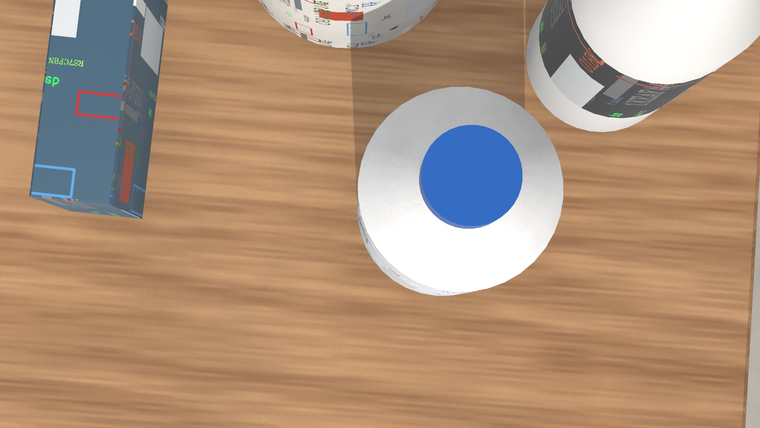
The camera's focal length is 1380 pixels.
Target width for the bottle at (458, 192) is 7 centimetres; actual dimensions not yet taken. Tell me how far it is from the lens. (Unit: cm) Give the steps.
Physical span ~ 6.6 cm
Edge pixels: (358, 191), (563, 191)
Span in pixels = 563 - 358 = 205 px
Distance = focal length * physical span / span in pixels = 1380 * 6.6 / 205 = 44.4 cm
